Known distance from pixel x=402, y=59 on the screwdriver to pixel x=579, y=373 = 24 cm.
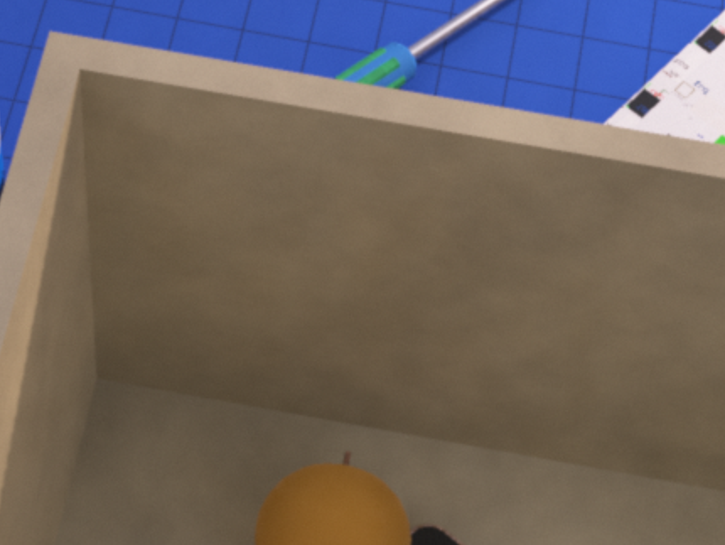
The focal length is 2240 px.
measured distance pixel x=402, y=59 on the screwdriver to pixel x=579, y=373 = 24 cm
